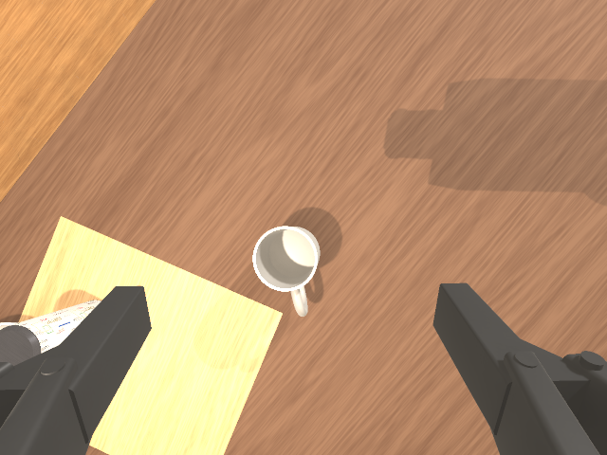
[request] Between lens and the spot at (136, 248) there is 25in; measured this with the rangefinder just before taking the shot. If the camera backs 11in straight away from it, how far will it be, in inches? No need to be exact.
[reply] That would be 36in.
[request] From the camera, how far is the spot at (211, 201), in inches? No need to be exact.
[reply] 25in from the camera.
